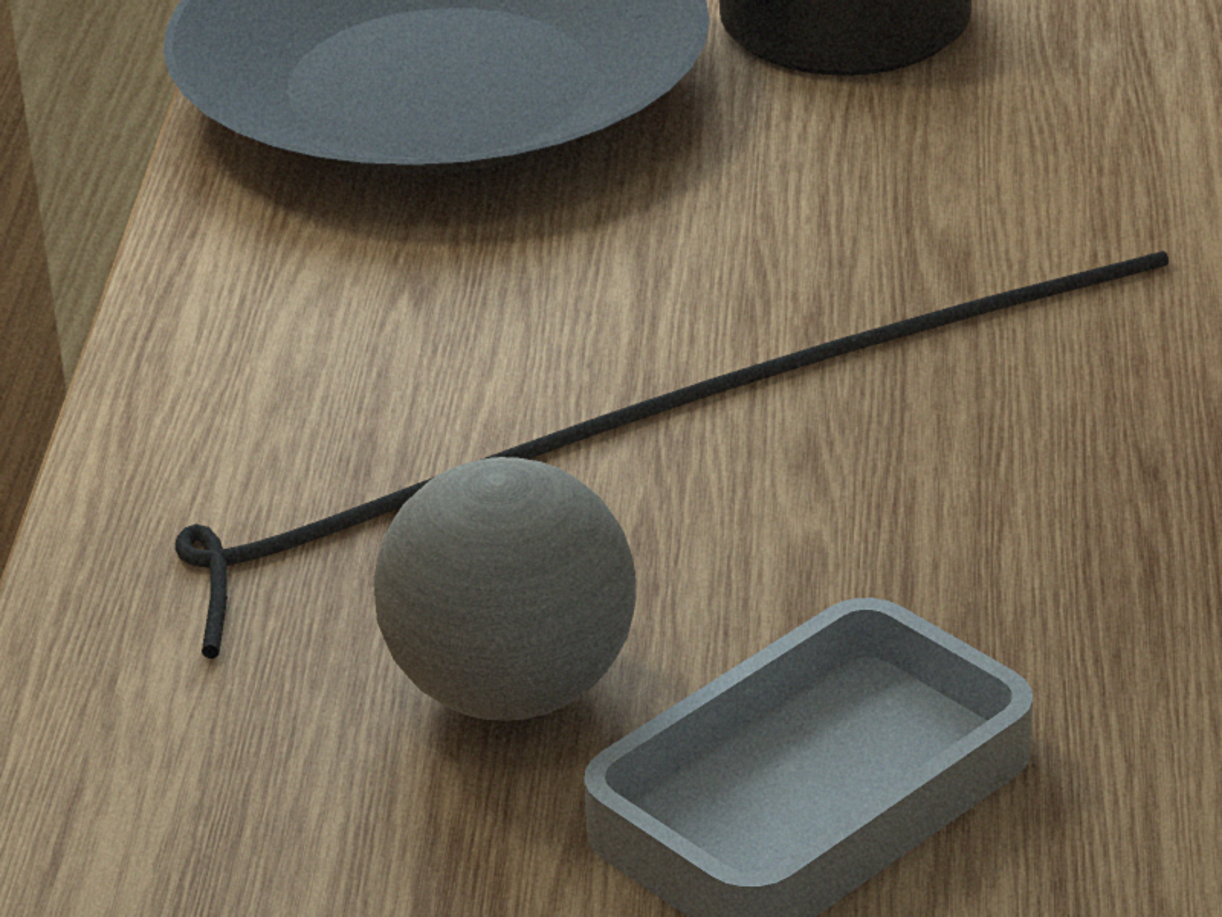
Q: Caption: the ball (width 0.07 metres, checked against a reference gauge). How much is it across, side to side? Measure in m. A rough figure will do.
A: 0.07 metres
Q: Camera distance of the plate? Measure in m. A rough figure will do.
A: 1.28 metres
